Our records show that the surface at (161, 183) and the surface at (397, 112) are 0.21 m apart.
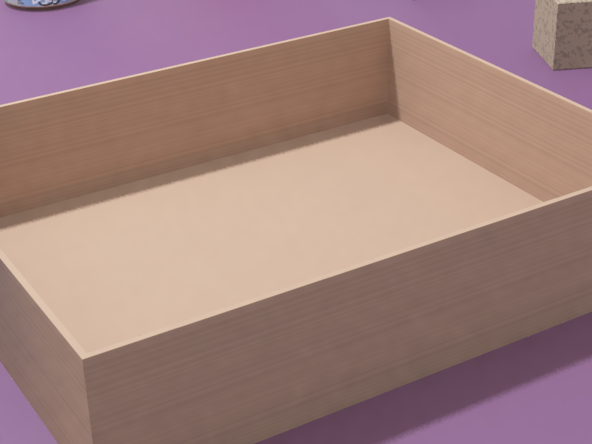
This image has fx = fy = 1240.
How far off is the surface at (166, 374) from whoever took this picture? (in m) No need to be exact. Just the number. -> 0.59
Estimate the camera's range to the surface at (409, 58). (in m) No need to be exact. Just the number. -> 0.96
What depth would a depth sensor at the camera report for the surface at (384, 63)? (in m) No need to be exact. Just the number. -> 0.98
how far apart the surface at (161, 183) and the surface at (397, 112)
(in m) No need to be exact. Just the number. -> 0.21
